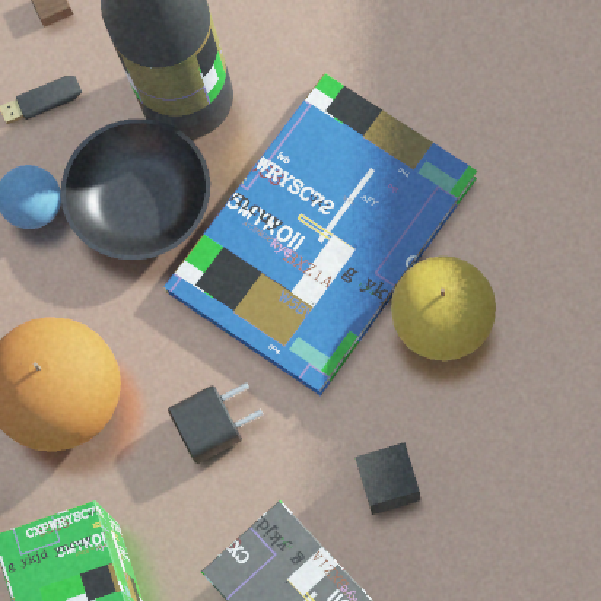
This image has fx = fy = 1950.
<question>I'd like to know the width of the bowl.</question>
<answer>9.1 centimeters.</answer>
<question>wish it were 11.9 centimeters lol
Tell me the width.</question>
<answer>9.1 centimeters.</answer>
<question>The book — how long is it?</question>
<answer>17.4 centimeters.</answer>
